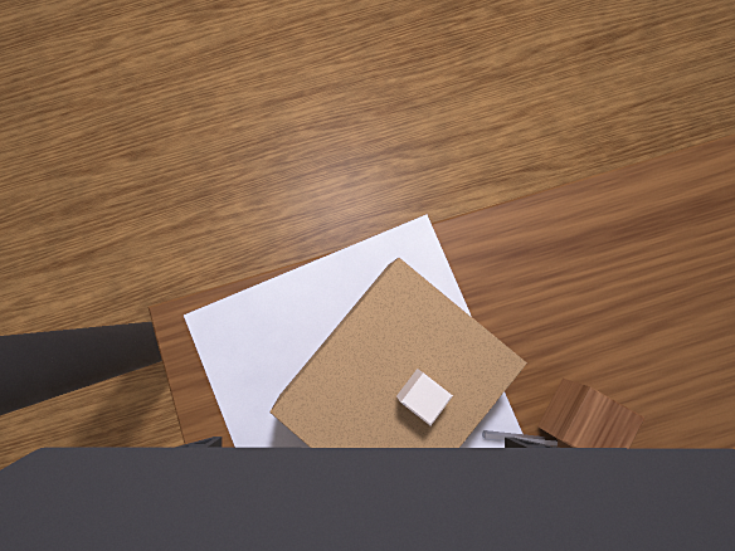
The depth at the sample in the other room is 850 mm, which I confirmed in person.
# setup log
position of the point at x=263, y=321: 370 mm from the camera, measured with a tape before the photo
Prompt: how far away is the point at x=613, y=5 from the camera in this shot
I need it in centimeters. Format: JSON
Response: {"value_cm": 106.2}

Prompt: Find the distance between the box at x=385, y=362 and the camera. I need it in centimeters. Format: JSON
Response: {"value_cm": 31.6}

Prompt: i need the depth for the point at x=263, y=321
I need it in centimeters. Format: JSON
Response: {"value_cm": 37}

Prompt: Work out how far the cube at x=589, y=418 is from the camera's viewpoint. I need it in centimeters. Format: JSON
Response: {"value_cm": 34.4}

